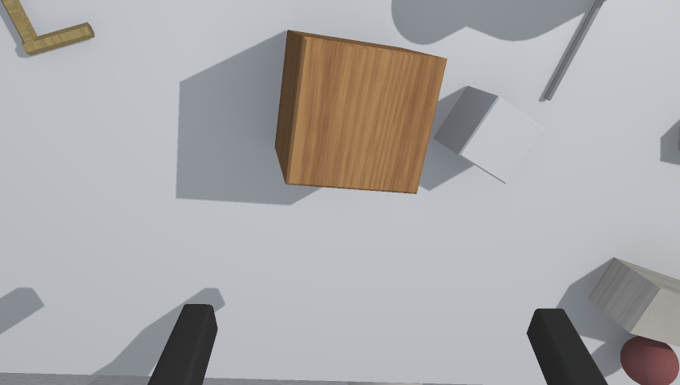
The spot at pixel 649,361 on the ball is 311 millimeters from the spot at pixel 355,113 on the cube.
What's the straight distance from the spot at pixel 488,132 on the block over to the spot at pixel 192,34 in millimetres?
155 millimeters
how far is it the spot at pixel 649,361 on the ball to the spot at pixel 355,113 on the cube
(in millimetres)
311 millimeters
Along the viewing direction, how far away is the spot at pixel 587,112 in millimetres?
284 millimeters
